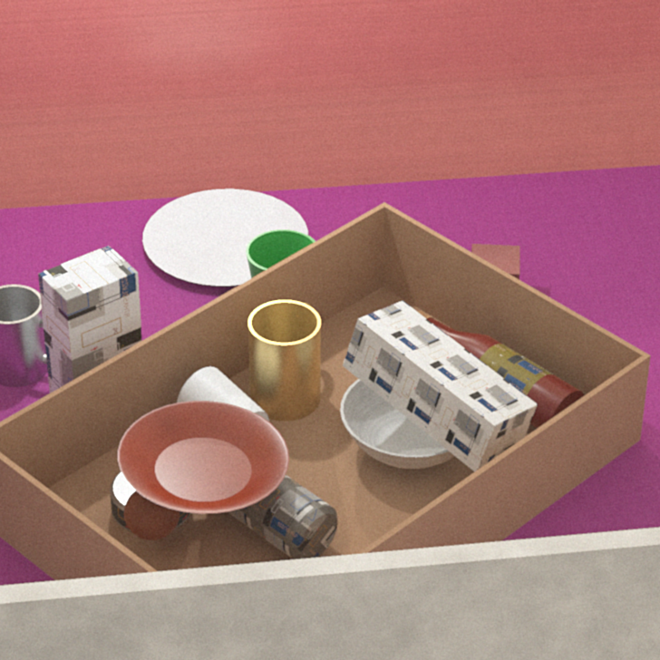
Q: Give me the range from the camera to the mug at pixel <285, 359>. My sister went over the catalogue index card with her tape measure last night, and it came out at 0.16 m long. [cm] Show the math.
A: Actual size ≈ 13.4 cm
Edge pixels: (284, 300), (284, 421)
Size in pixels = 421 - 300 = 121 px
Focal length ≈ 2210 px
Depth = focal length · actual size / size in pixels = 2210 · 13.4 / 121 = 244.7 cm
